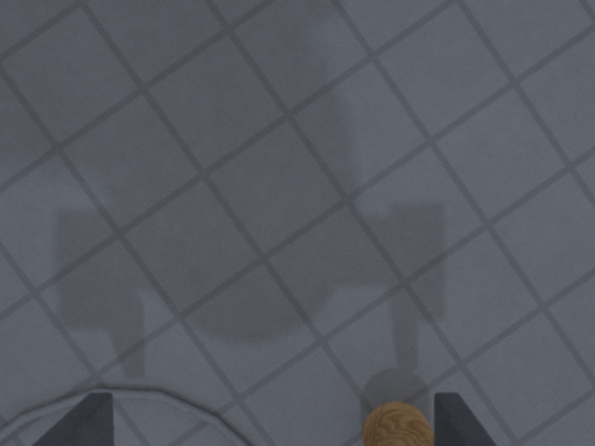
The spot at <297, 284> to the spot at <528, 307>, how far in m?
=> 0.078m
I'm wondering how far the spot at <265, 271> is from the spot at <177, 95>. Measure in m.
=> 0.065m
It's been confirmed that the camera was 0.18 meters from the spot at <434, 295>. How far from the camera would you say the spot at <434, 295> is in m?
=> 0.18m
